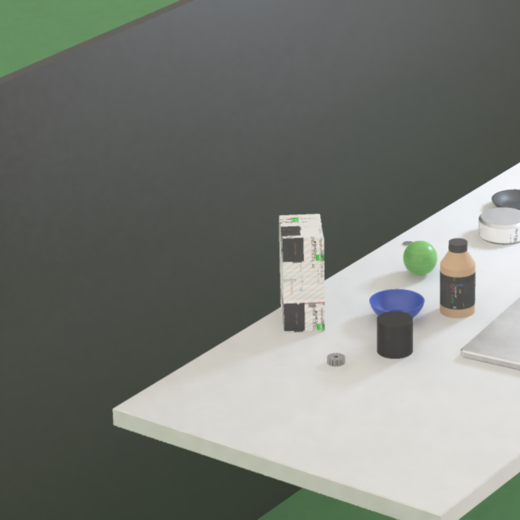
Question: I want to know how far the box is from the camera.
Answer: 3.95 m.

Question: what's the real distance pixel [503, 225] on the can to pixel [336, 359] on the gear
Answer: 0.53 m.

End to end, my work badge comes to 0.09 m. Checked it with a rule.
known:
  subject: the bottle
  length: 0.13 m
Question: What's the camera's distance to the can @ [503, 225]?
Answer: 4.4 m.

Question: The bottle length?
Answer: 0.13 m.

